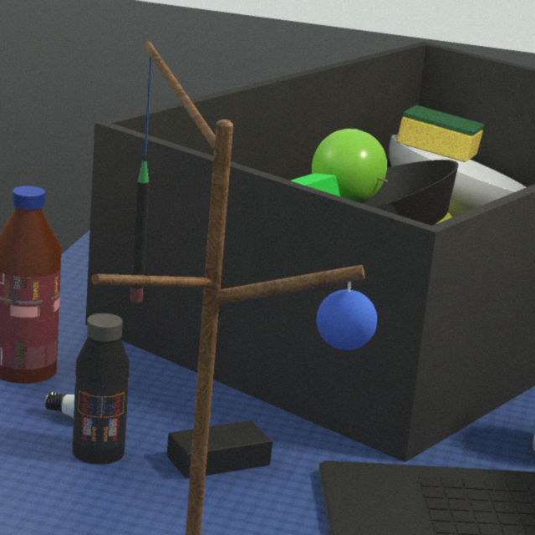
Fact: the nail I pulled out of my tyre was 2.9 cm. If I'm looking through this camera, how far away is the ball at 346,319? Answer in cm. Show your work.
Actual size ≈ 3.8 cm
Edge pixels: (317, 320), (376, 320)
Size in pixels = 376 − 317 = 59 px
Focal length ≈ 1570 px
Distance = focal length × actual size / size in pixels = 1570 × 3.8 / 59 = 101.1 cm
